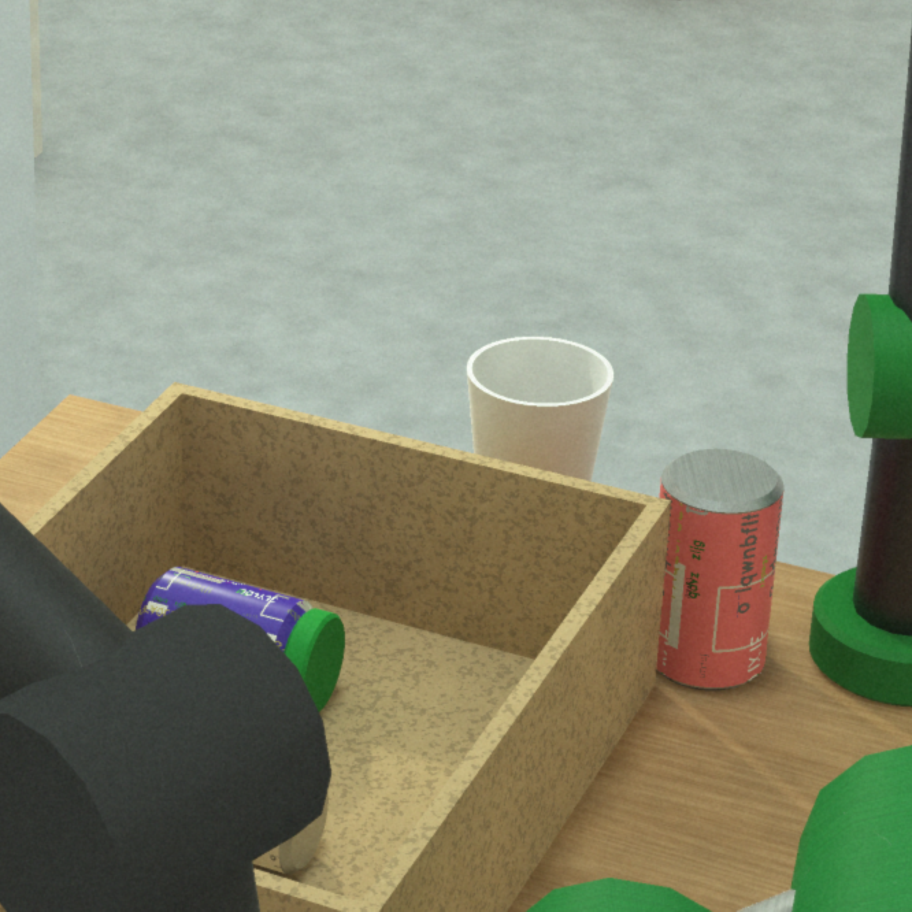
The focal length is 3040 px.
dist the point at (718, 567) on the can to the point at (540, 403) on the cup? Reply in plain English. Straight-line distance, the point at (718, 567) on the can to the point at (540, 403) on the cup: 0.22m.
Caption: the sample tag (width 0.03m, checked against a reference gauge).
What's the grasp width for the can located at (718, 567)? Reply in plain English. Width-wise, the can located at (718, 567) comes in at 0.06m.
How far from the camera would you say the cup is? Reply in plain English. The depth at the cup is 1.84m.
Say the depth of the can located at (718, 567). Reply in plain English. The can located at (718, 567) is at a depth of 1.65m.
